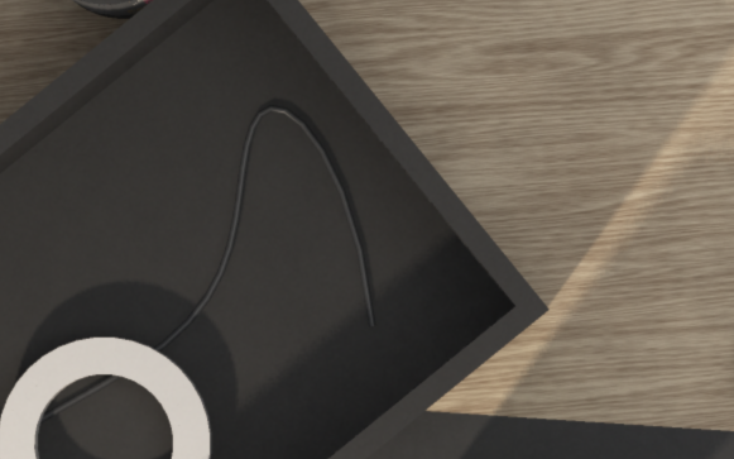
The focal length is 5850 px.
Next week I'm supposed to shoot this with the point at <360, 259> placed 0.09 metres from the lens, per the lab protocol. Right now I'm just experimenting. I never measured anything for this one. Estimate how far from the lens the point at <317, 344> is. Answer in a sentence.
Its depth is about 3.22 metres.
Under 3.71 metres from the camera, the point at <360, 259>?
Yep.
